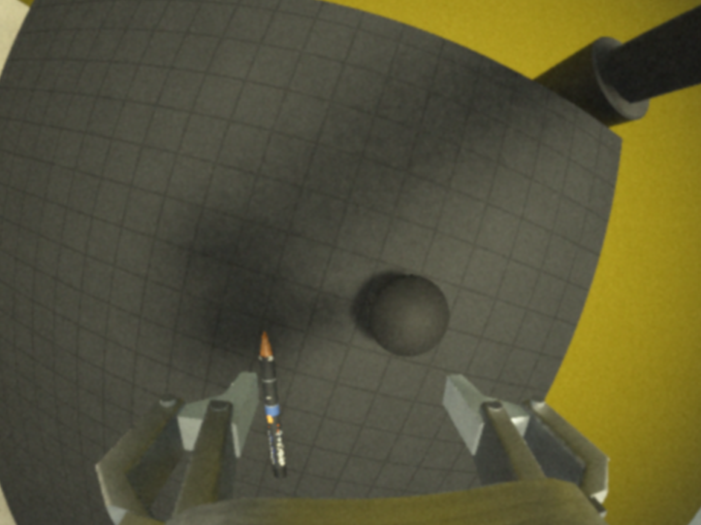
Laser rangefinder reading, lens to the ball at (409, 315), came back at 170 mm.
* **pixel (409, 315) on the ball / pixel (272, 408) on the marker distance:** 116 mm
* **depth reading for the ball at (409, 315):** 170 mm
